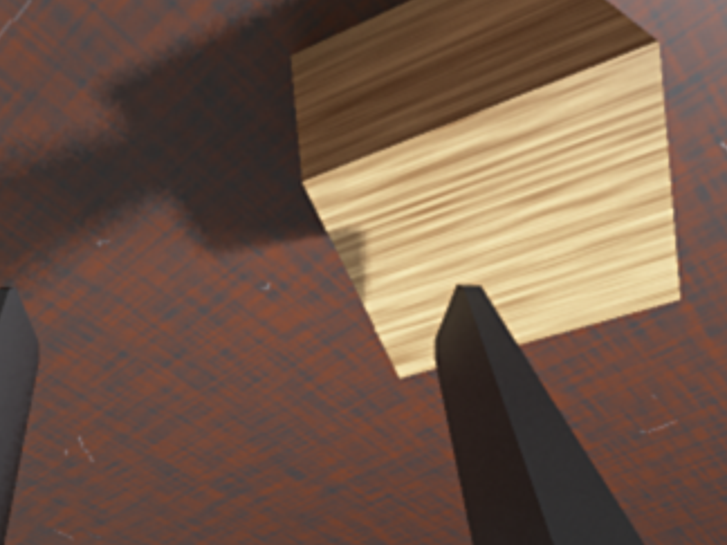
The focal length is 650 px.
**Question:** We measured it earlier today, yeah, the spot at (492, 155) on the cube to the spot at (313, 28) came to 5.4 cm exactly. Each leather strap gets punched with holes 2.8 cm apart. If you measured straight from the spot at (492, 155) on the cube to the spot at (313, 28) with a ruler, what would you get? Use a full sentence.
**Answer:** Going straight from the spot at (492, 155) on the cube to the spot at (313, 28) covers 5.4 cm.

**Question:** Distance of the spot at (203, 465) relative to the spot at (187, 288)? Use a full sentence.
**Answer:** The 3D distance between the spot at (187, 288) and the spot at (203, 465) comes to 8.4 cm.

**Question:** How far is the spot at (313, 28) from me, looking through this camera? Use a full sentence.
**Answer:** The spot at (313, 28) is at a depth of 13.2 cm.

